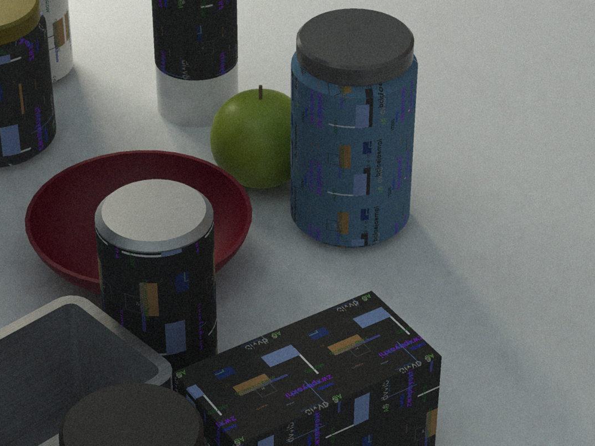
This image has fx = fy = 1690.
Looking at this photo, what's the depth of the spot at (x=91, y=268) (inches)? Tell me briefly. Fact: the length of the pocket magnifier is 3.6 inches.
Maybe 42.7 inches.
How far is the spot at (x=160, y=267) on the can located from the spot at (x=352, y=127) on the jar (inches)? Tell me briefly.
Somewhere around 7.3 inches.
